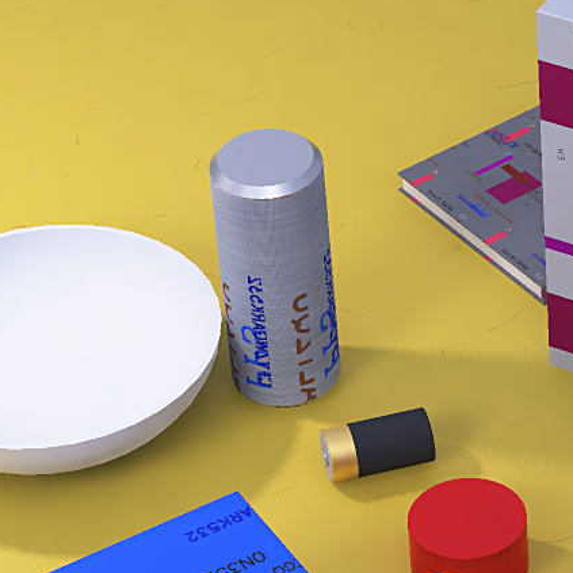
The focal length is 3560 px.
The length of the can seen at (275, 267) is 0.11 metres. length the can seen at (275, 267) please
The longest visible dimension of the can seen at (275, 267) is 0.11 metres.

